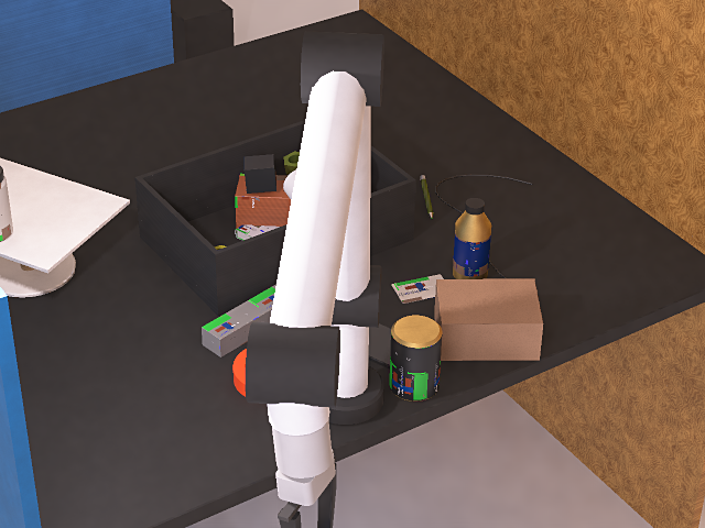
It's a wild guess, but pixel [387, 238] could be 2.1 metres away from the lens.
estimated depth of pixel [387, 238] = 2.62 metres
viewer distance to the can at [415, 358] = 2.27 metres
